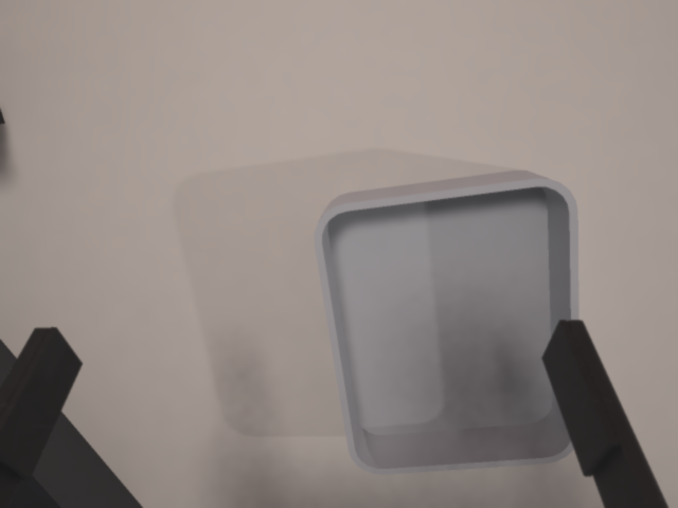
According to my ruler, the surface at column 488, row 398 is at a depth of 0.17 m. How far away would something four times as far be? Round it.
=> 0.68 m.
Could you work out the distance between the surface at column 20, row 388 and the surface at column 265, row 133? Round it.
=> 0.1 m.
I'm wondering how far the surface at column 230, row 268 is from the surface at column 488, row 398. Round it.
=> 0.1 m.
